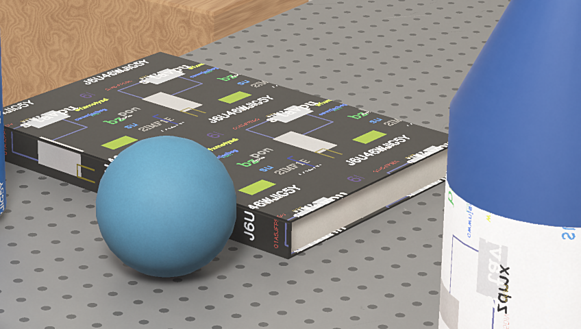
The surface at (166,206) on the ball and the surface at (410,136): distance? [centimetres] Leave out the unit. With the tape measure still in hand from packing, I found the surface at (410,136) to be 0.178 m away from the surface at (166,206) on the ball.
17.8
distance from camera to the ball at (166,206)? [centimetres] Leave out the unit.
81
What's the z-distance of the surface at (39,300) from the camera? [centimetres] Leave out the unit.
82.1
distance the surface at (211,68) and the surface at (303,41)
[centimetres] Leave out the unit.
11
